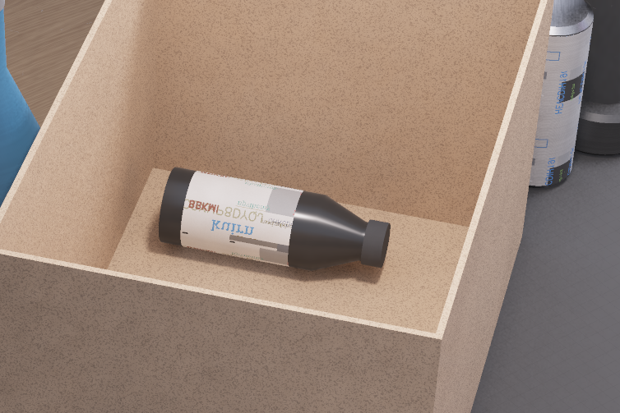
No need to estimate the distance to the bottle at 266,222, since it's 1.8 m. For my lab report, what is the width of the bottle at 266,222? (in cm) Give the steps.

Depth = 180.0 cm (from the question)
Opposite edges: (267, 262), (281, 186)
Apparent size = sqrt((281 - 267)^2 + (262 - 186)^2) = 77 px
Focal length ≈ 3110 px
Physical size = depth * apparent size / focal length = 180.0 * 77 / 3110 = 4.5 cm
